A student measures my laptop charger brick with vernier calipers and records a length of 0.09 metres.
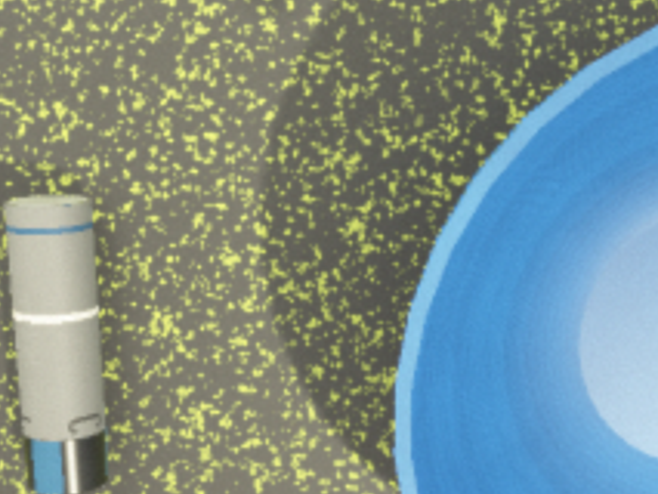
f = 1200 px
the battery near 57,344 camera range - 0.26 metres.
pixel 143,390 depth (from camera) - 0.281 metres.
